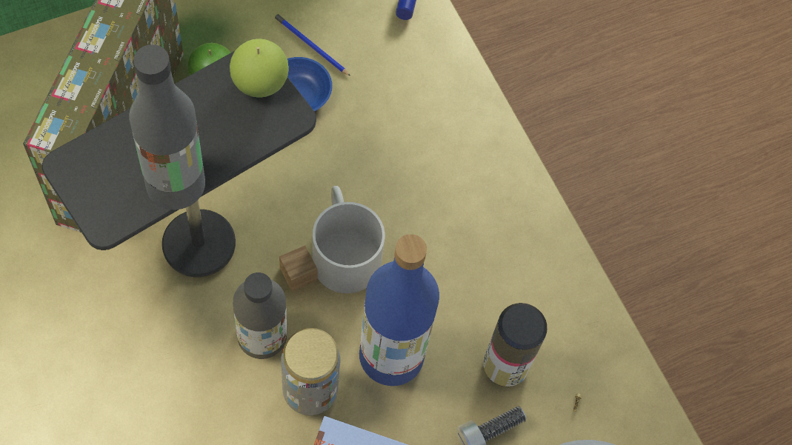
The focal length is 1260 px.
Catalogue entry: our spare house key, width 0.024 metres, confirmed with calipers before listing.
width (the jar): 0.06 metres
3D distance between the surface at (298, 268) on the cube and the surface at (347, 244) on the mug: 0.08 metres
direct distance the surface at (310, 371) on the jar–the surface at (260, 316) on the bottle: 0.08 metres
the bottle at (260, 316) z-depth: 1.36 metres
